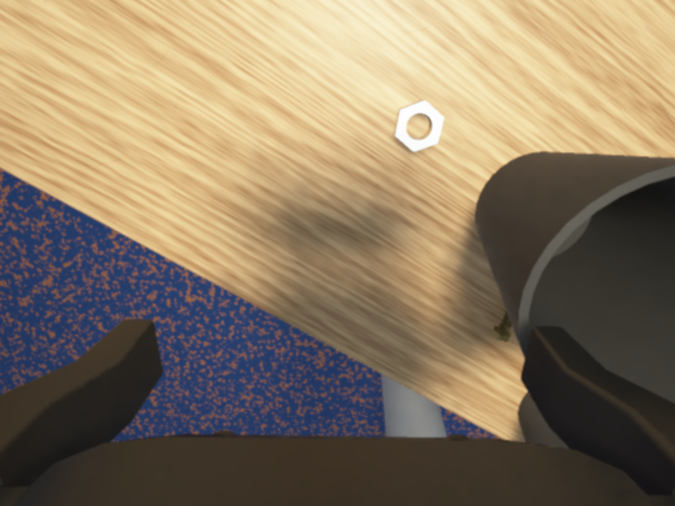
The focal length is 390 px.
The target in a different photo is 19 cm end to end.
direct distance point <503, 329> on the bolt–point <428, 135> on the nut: 11.6 cm
